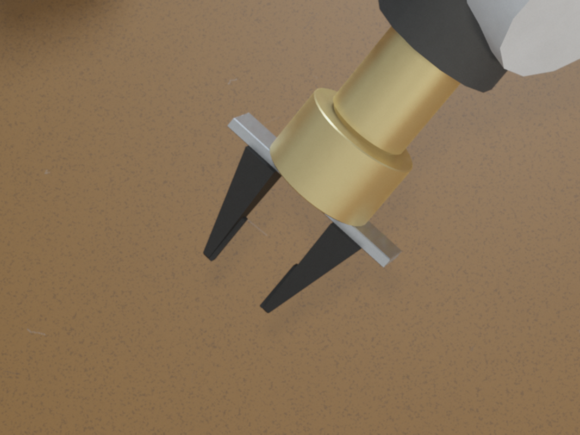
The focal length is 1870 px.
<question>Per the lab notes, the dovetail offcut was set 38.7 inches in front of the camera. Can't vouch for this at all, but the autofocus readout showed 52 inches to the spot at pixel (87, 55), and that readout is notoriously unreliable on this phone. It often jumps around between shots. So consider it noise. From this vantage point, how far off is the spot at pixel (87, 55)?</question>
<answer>around 48.6 inches</answer>
